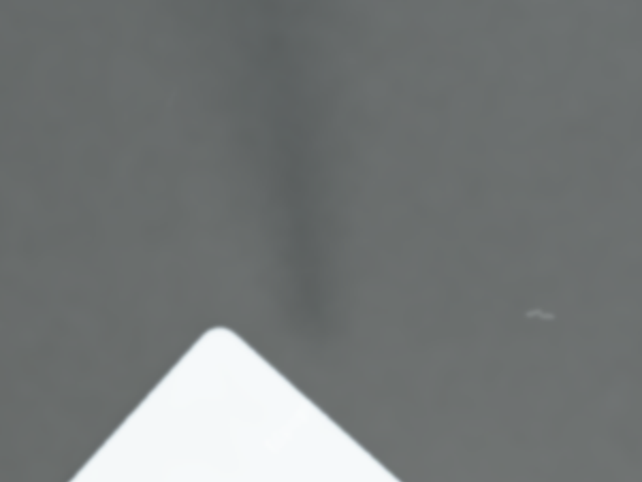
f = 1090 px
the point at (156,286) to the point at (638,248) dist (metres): 0.078
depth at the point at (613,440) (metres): 0.179
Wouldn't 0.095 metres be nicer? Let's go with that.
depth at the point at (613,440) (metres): 0.179
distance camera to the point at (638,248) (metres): 0.179
